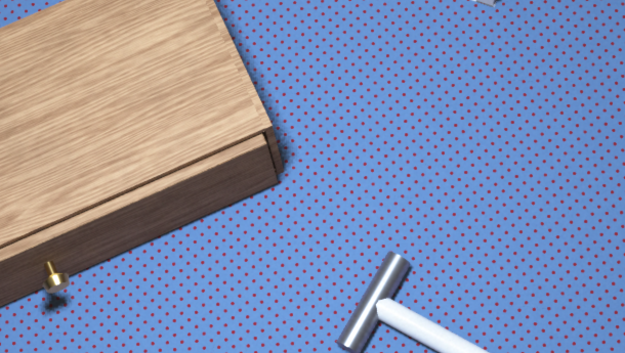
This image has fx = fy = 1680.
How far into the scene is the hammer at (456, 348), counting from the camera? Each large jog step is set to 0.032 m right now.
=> 1.71 m
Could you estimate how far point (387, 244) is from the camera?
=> 1.77 m
